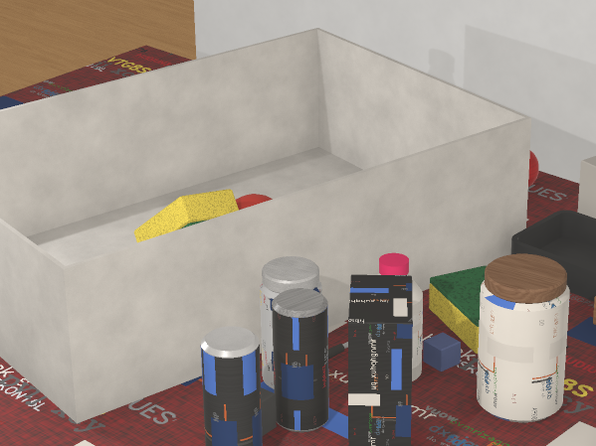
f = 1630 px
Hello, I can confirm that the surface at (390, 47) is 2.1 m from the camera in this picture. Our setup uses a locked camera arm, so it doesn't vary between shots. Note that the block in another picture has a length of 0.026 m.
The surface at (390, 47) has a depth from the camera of 2.1 m.
